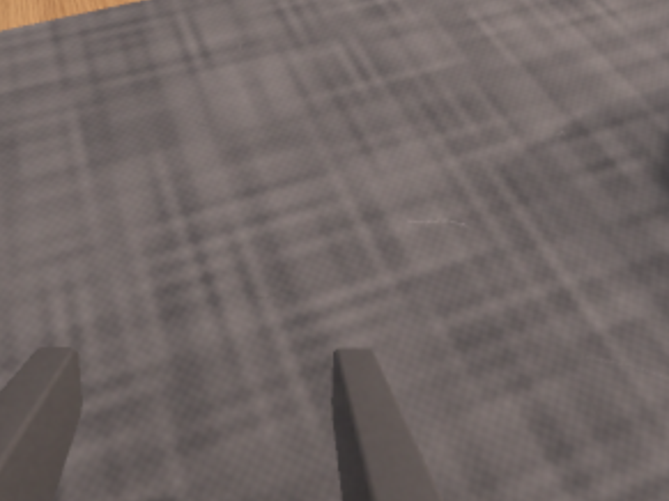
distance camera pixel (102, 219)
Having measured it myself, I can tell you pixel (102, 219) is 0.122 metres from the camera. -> 0.122 metres
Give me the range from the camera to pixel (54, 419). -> 0.082 metres
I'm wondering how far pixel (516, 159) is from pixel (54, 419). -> 0.098 metres
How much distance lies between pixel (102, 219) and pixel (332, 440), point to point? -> 0.057 metres
